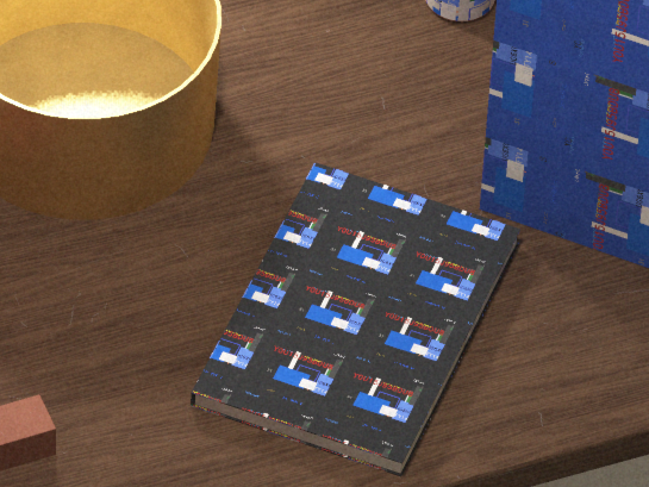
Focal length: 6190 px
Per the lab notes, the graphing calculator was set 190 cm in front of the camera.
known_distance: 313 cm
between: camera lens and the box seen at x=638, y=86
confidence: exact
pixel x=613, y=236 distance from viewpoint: 322 cm.
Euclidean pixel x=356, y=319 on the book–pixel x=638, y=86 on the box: 19 cm.
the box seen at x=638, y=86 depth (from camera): 313 cm.
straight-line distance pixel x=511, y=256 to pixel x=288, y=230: 12 cm.
